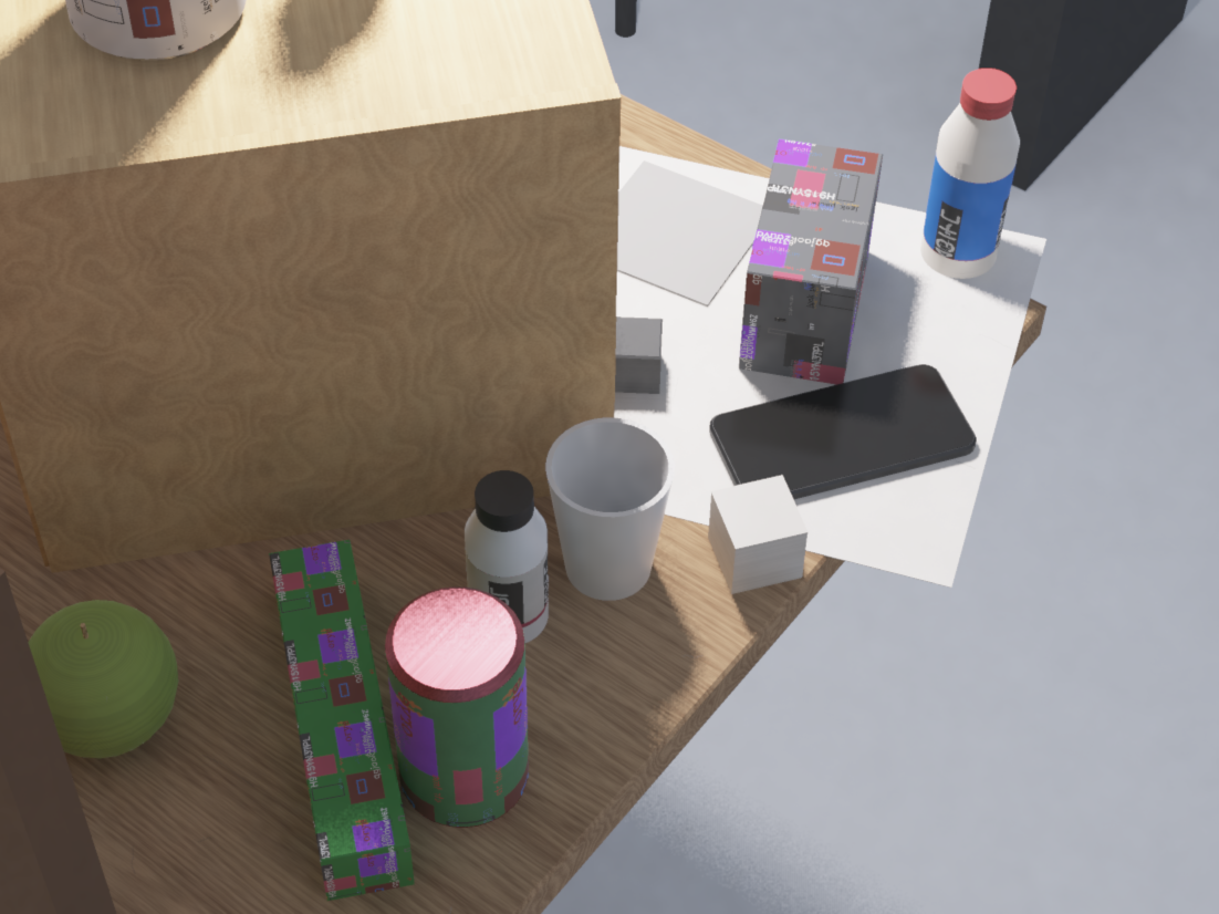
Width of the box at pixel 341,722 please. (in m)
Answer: 0.043 metres
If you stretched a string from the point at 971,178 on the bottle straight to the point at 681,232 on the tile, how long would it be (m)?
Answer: 0.187 metres
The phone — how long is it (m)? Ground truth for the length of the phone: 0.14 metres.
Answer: 0.14 metres
